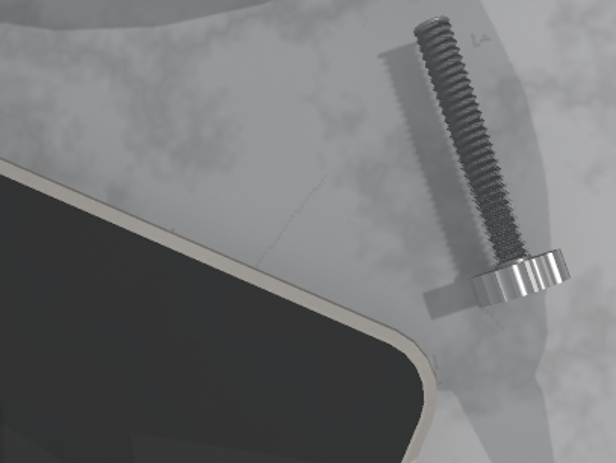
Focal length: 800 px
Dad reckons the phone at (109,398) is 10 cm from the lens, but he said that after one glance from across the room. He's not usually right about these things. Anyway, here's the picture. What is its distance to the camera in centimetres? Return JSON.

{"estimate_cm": 13}

